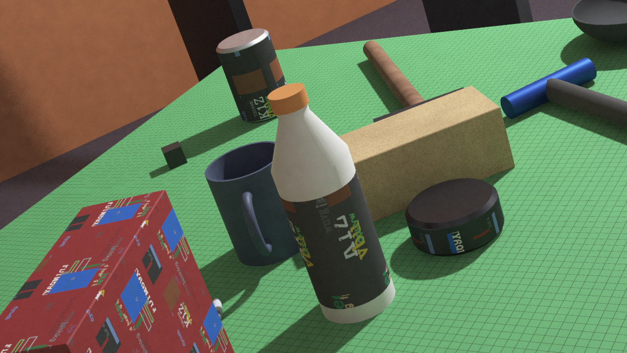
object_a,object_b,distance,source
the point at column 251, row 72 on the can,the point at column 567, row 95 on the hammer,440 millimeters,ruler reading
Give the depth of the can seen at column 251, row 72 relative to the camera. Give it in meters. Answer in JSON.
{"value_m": 1.292}
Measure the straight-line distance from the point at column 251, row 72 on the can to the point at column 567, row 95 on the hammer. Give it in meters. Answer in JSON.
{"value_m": 0.44}
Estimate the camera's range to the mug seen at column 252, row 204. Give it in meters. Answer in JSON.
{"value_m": 0.905}
